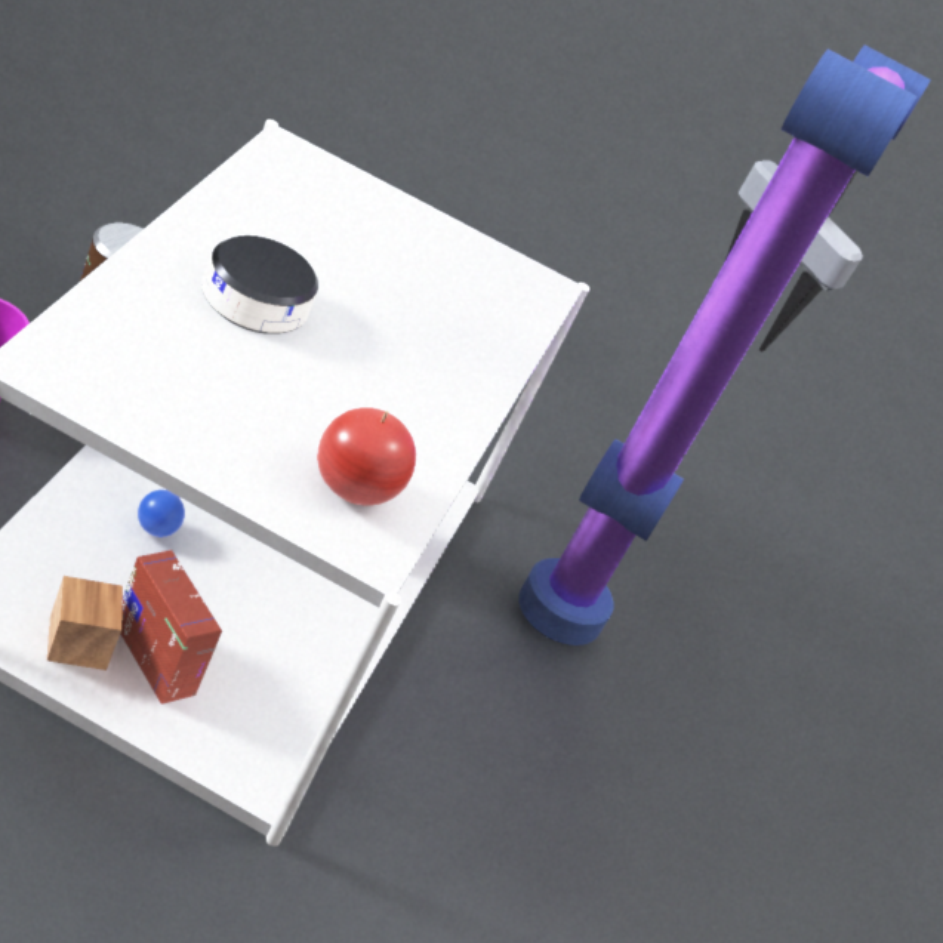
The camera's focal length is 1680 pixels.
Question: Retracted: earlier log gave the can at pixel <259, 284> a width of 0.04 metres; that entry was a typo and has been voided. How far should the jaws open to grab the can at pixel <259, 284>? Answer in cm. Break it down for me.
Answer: Distance from the camera ≈ 124.8 cm
Edges: (208, 267), (313, 302)
Apparent span = √((313 - 208)² + (302 - 267)²) = 111 px
Actual span = distance from the camera × apparent span / focal length = 124.8 × 111 / 1680 = 8.2 cm
